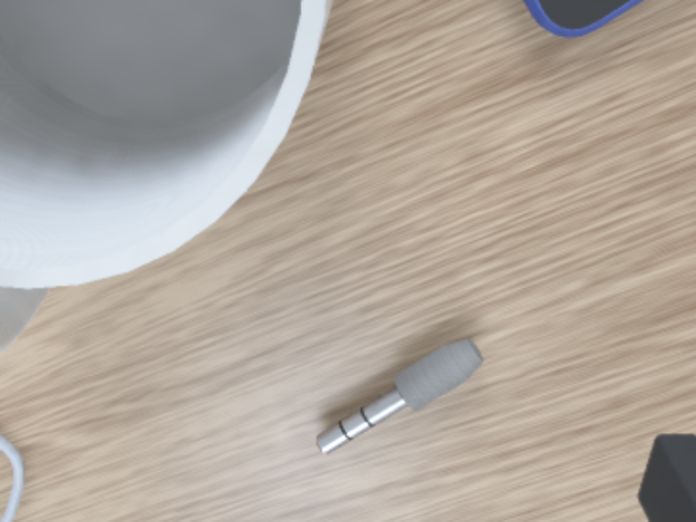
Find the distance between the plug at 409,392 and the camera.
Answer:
22.2 centimeters
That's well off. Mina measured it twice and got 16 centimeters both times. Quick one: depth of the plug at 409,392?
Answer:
16 centimeters
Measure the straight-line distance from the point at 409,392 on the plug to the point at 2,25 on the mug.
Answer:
10 centimeters
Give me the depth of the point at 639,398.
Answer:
16.9 centimeters
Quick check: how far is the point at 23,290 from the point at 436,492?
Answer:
9.9 centimeters
